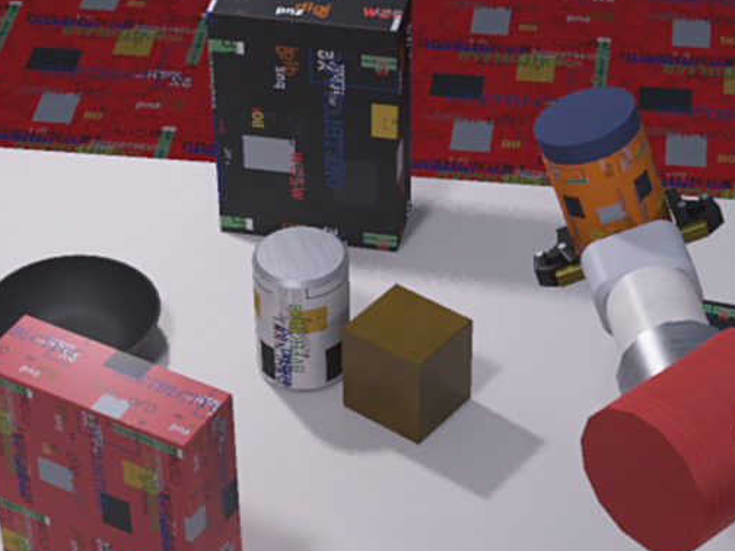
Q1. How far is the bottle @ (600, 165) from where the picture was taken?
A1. approximately 1.43 m

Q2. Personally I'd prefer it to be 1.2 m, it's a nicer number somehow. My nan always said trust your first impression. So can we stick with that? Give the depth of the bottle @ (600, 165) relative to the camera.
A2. approximately 1.43 m

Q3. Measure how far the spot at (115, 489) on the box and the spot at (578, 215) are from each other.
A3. approximately 0.35 m

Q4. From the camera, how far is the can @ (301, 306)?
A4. approximately 1.73 m

